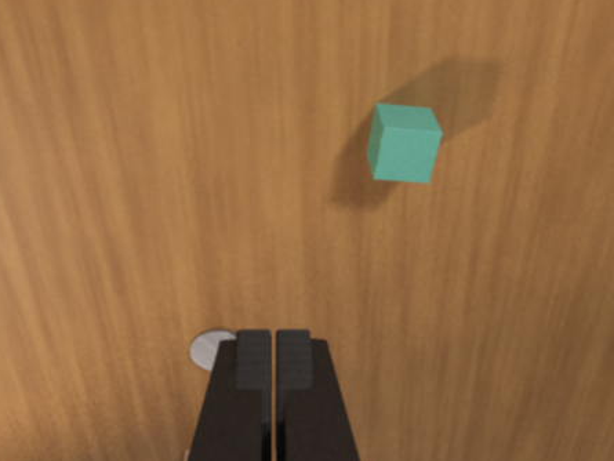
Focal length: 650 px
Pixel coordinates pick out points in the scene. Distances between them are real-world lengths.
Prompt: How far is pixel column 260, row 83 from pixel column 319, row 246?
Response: 74 mm

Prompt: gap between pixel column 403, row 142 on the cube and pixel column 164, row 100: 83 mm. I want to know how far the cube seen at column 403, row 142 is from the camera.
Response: 214 mm.

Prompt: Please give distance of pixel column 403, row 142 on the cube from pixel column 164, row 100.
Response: 83 mm, as you mentioned.

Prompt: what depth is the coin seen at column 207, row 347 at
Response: That's 288 mm.

